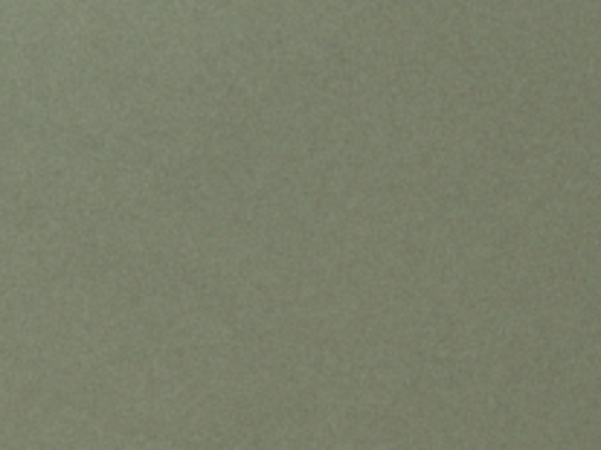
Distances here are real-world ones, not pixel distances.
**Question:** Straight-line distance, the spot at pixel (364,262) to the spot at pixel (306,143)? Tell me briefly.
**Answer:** Just about 0.04 meters.

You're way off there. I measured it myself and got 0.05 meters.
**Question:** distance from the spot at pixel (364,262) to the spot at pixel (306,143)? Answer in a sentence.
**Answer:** The stated value is 0.05 meters.

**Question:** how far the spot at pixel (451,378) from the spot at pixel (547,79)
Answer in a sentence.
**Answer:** I get 0.12 meters.

